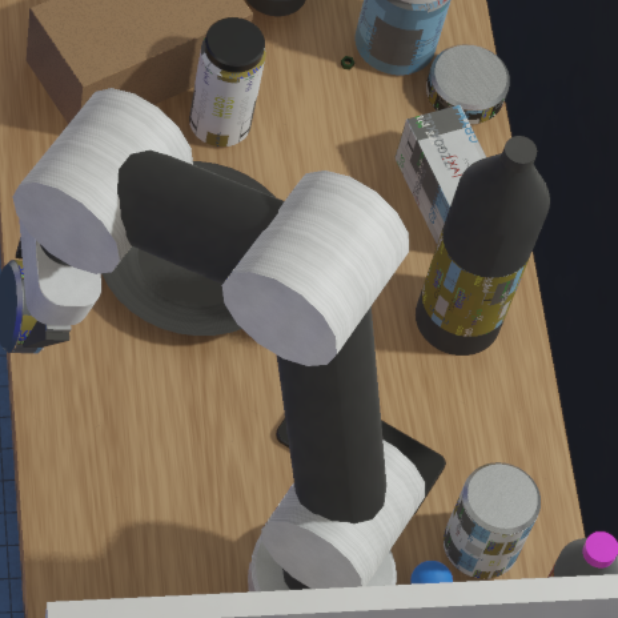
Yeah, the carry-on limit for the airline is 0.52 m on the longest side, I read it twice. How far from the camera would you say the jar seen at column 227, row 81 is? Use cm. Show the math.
Physical span ≈ 6.3 cm
Opposite edges: (196, 75), (258, 88)
Span in the image = √((258 - 196)² + (88 - 75)²) = 63 px
Focal length ≈ 2590 px
Depth = focal length × physical span / span in the image = 2590 × 6.3 / 63 = 259.0 cm
